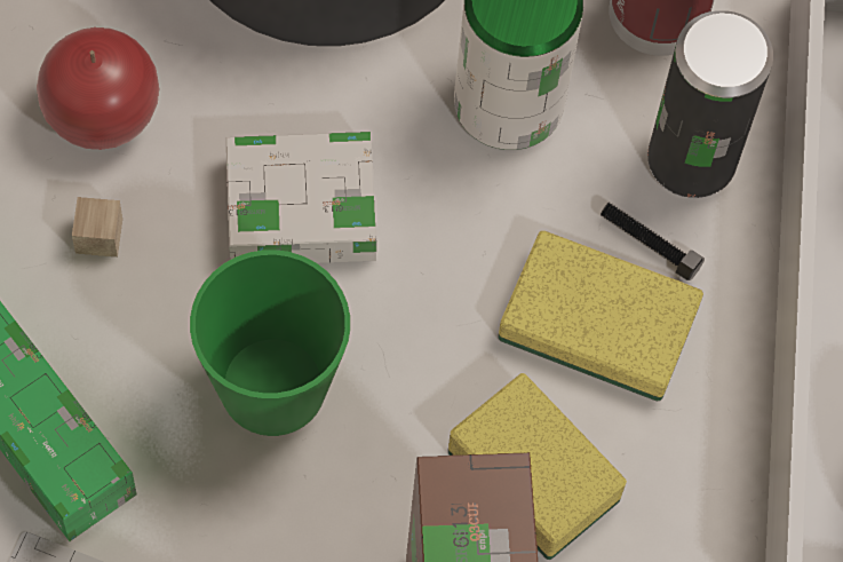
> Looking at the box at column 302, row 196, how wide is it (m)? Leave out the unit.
0.08
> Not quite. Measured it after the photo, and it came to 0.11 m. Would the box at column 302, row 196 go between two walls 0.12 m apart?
yes
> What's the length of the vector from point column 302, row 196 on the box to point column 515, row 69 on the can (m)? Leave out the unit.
0.19
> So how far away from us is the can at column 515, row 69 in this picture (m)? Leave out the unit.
1.85
